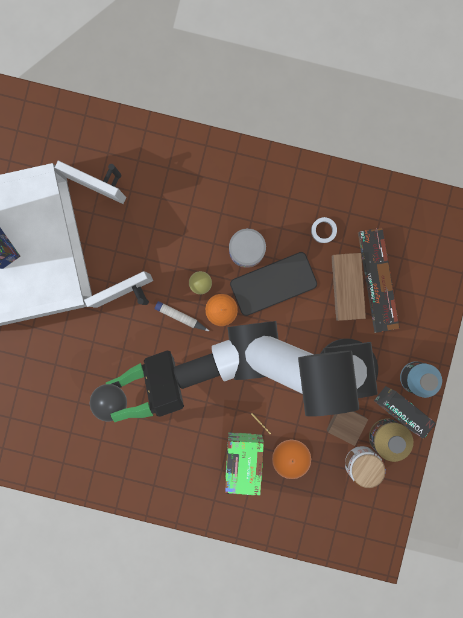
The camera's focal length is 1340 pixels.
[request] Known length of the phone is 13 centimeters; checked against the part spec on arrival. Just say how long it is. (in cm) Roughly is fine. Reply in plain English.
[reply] It's 13 centimeters long.
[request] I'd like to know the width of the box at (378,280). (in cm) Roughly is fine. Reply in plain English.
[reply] 4 centimeters wide.
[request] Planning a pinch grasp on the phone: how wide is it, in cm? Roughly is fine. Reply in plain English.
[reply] 6 centimeters wide.
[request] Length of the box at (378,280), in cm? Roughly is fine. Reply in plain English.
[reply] It's 16 centimeters long.
